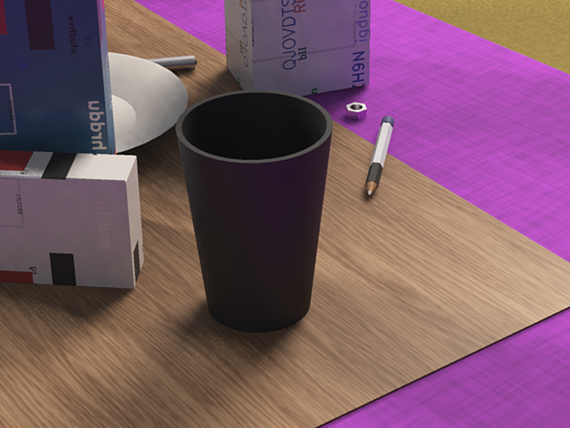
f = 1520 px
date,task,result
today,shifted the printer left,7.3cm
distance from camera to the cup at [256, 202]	76.7cm
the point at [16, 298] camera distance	85.2cm
